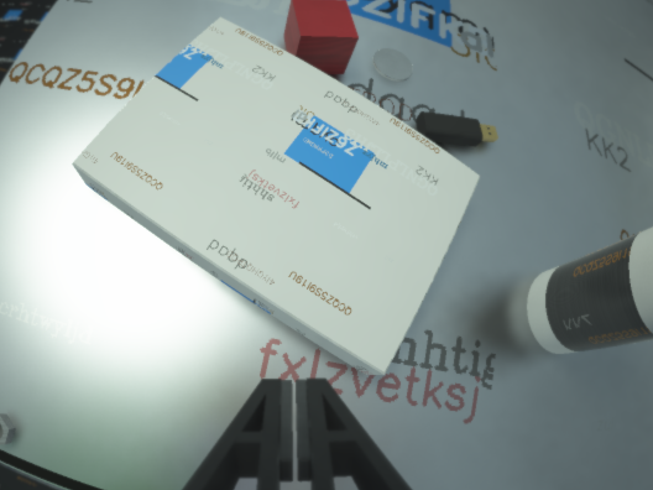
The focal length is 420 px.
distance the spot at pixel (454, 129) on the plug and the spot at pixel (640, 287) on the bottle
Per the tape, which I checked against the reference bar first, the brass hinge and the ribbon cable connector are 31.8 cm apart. 12.4 cm
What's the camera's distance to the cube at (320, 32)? 18.7 cm
